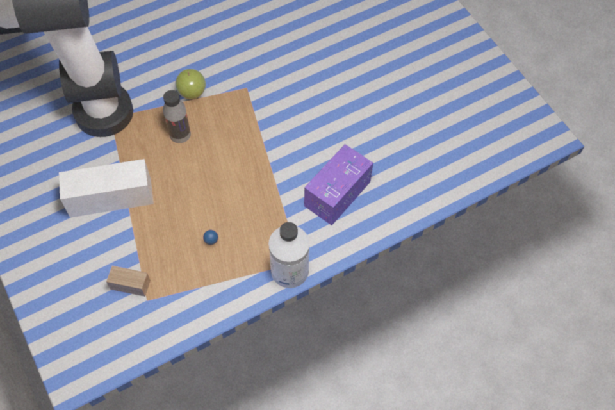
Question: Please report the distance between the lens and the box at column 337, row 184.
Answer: It's 1.45 m away.

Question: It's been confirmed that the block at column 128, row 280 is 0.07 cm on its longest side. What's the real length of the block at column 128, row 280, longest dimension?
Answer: It looks closer to 0.07 m, so I'd double-check that 0.07 cm.

